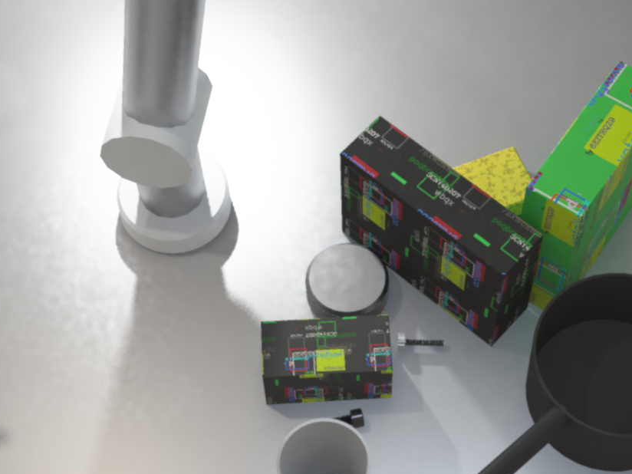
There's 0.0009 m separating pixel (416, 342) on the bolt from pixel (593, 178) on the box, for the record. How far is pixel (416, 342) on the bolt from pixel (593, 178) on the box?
0.0009 m can't be right. It looks like about 0.26 m.
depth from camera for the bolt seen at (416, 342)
1.49 m
